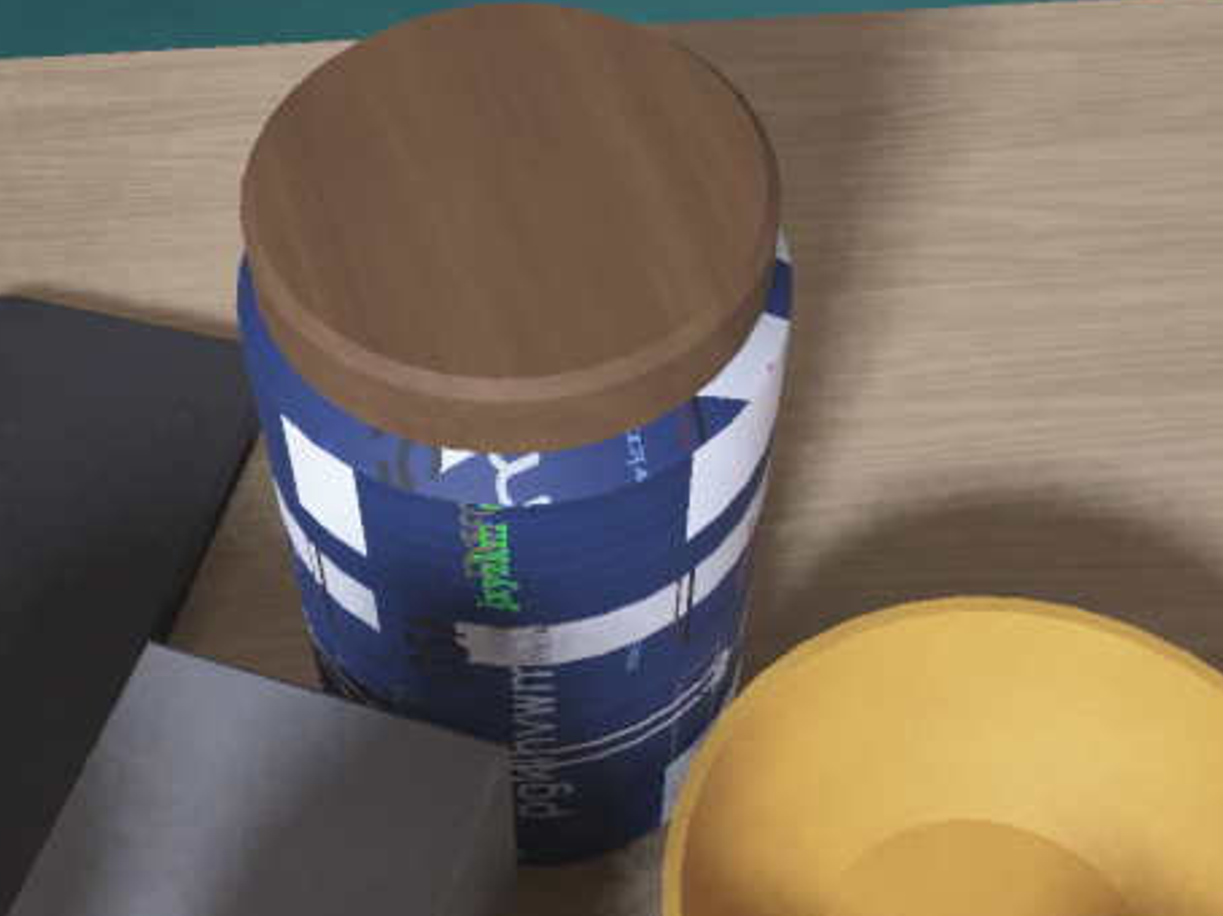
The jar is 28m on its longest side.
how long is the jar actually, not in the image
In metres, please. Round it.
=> I think there's been a mix-up: it looks like 0.13m, not 28m.
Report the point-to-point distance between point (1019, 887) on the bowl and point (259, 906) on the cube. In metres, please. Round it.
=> Around 0.14m.
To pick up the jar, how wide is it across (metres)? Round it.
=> Around 0.07m.
